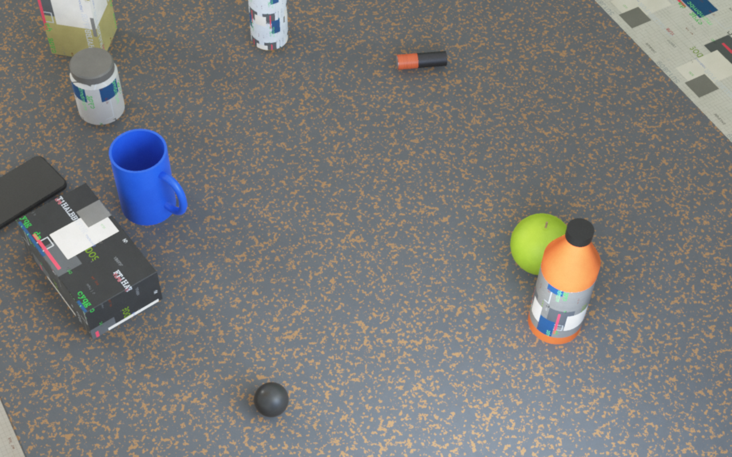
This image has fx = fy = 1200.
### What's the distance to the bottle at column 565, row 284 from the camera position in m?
1.33 m

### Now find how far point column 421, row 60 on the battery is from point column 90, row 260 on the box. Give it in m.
0.56 m

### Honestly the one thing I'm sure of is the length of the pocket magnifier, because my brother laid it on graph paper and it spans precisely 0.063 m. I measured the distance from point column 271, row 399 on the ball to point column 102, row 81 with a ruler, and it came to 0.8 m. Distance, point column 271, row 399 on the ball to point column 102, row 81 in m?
0.8 m

